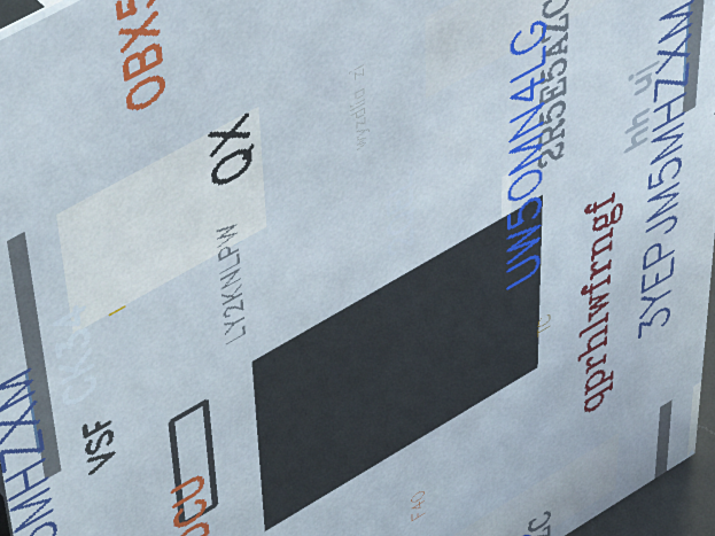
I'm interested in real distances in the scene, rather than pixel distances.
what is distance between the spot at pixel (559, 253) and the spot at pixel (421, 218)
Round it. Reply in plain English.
The distance is about 5 cm.

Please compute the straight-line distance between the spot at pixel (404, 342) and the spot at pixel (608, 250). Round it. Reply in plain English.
About 5 cm apart.

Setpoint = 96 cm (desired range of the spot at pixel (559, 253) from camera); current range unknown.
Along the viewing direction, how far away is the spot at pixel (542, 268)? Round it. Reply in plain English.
It's about 57 cm away.

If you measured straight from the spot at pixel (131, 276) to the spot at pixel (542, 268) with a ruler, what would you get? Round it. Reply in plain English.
I get 11 cm.

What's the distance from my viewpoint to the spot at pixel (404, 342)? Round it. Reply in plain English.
Close to 55 cm.

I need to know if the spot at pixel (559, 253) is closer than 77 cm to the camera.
Yes

